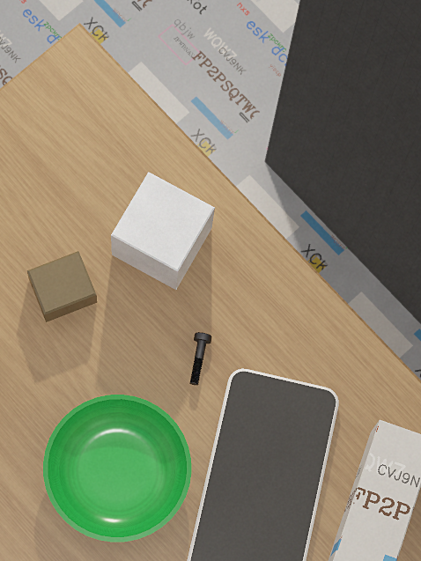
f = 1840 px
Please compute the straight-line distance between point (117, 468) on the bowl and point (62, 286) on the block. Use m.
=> approx. 0.12 m
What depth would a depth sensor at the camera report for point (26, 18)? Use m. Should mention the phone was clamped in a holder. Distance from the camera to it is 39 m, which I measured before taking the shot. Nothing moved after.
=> I think there's been a mix-up: it looks like 2.147 m, not 39 m.
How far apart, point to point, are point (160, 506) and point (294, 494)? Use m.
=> approx. 0.085 m
